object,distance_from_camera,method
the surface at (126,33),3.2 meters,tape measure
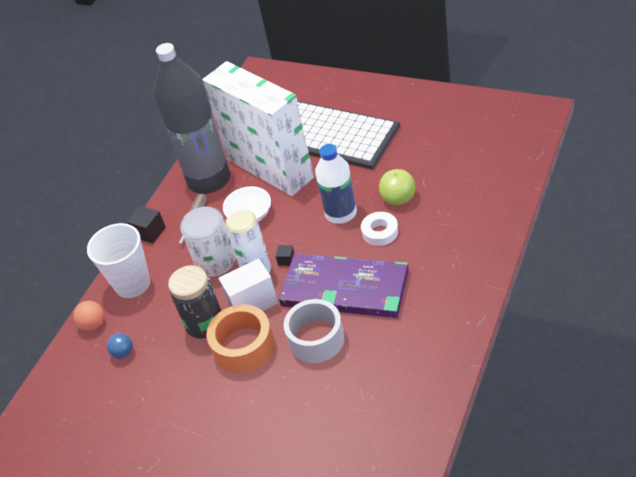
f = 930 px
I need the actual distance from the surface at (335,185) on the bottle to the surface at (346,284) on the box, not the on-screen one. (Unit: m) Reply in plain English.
Straight line: 0.15 meters.
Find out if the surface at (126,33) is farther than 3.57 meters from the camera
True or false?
false
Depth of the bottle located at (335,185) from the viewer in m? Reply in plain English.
1.36 meters from the camera.
